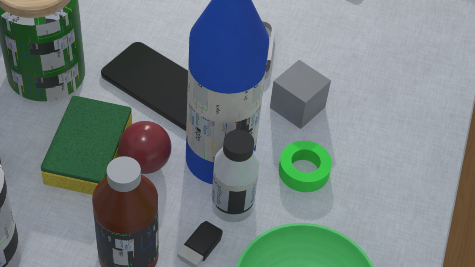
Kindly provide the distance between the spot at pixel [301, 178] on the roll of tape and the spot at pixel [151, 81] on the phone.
22 centimeters.

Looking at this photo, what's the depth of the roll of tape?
97 centimeters.

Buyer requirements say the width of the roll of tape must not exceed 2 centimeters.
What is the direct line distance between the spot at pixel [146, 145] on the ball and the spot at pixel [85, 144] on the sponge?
7 centimeters.

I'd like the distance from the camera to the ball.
94 centimeters.

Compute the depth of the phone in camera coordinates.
106 centimeters.

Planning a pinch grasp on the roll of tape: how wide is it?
6 centimeters.

